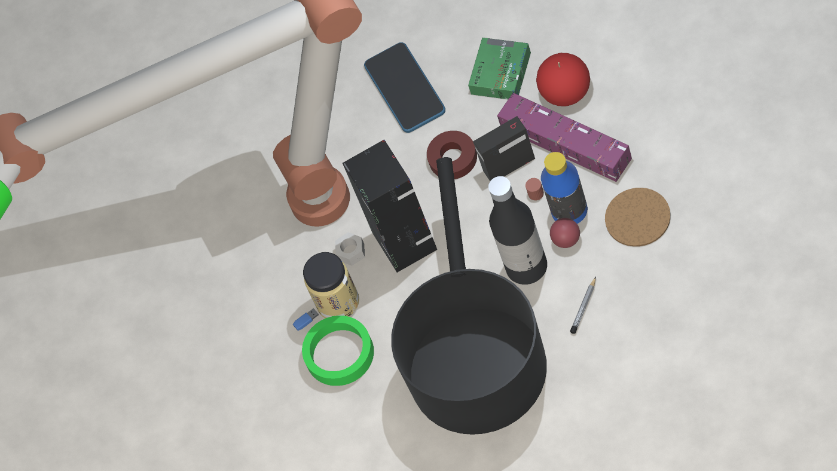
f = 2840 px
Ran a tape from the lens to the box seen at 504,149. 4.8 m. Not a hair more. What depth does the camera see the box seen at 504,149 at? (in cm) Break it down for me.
Depth ≈ 480.0 cm (your figure)
No estimate is needed, so the answer is 480.0 cm.
